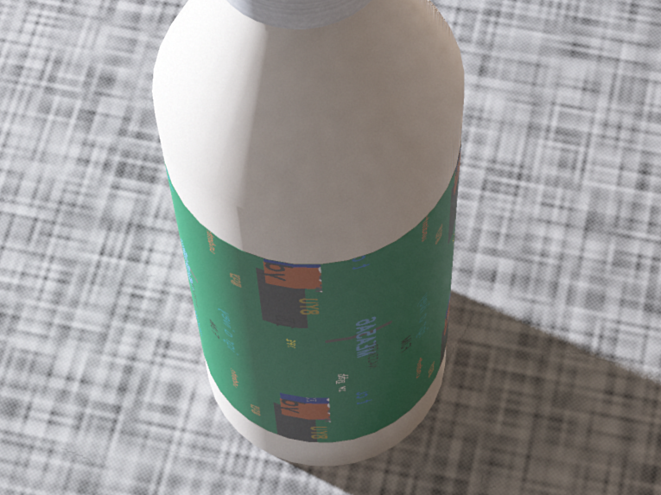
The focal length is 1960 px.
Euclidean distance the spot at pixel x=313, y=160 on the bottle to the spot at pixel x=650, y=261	16 centimetres
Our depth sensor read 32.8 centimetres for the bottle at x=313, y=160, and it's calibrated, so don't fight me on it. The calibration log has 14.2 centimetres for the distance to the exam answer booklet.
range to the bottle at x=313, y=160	32.8 centimetres
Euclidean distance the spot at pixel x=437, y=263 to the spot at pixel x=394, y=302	1.2 centimetres
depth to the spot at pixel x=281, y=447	43.9 centimetres
